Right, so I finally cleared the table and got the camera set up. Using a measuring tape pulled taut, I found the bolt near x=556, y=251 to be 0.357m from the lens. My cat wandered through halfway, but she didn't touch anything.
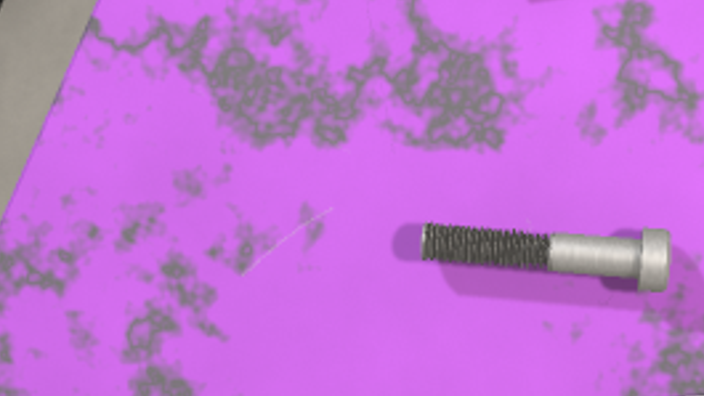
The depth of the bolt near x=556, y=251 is 0.357m.
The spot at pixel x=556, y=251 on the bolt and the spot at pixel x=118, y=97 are 0.146m apart.
